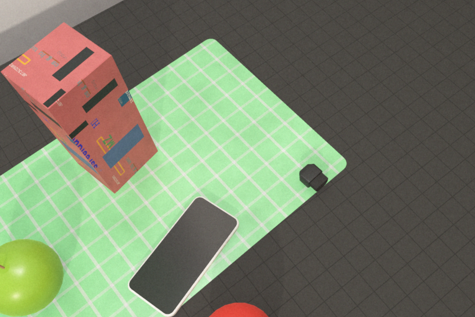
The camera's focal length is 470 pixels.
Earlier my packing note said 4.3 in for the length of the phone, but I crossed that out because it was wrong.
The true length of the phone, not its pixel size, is 5.5 in.
